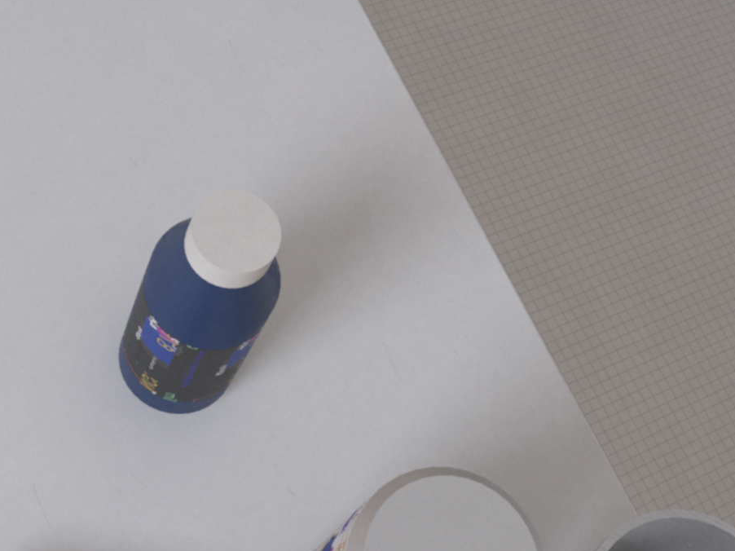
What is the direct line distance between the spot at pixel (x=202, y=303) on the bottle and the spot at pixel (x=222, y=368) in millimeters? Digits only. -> 49
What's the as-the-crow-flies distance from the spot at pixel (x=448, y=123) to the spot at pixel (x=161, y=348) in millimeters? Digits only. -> 1134
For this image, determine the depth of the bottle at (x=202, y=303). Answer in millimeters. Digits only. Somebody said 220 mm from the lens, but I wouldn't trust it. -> 493
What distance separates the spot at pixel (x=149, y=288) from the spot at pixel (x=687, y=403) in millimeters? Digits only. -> 1152
